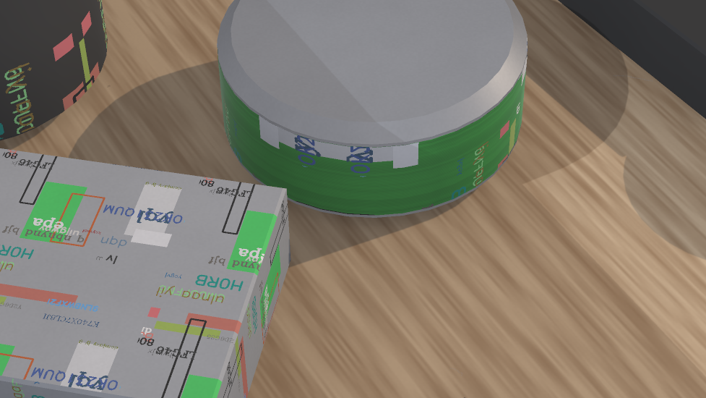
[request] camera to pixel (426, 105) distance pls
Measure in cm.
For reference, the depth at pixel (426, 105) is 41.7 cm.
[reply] 41.7 cm.
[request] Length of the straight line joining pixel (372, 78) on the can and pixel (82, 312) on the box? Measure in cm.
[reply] 10.1 cm.
